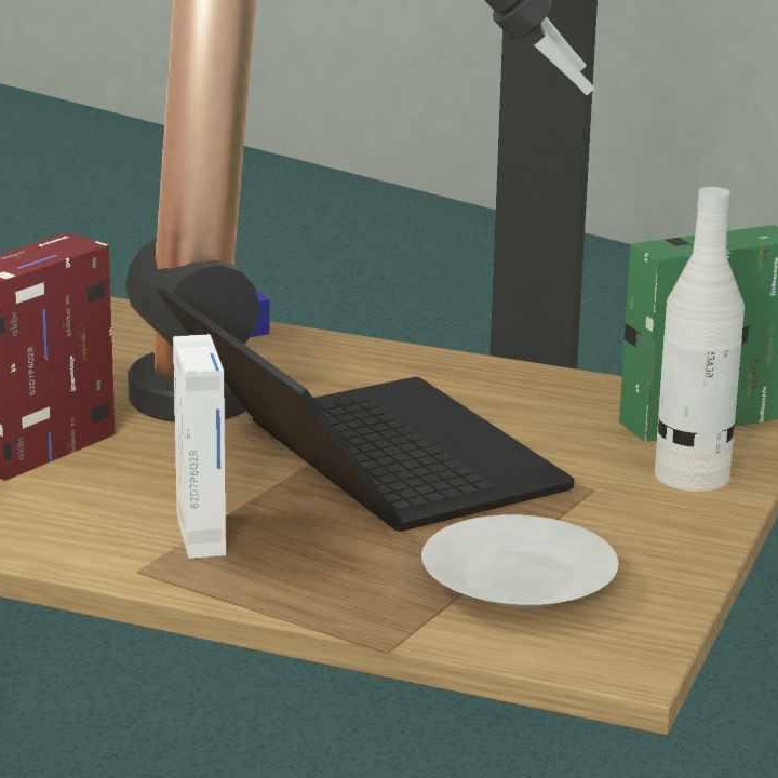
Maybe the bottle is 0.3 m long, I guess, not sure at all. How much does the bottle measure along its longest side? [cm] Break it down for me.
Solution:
Distance ≈ 215.8 cm
Endpoints: (690, 489), (715, 187)
Span in pixels = √((715 − 690)² + (489 − 187)²) = 303 px
Focal length ≈ 2210 px
Real span = distance × span in pixels / focal length = 215.8 × 303 / 2210 = 29.6 cm
